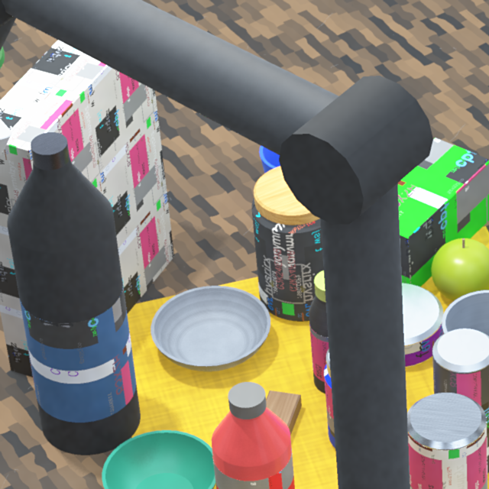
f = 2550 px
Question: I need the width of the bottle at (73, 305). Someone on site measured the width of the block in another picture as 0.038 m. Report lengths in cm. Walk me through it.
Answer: Distance ≈ 214.2 cm
Edges: (20, 300), (122, 286)
Size in pixels = √((122 − 20)² + (300 − 286)²) = 103 px
Physical size = distance × size in pixels / focal length = 214.2 × 103 / 2550 = 8.7 cm
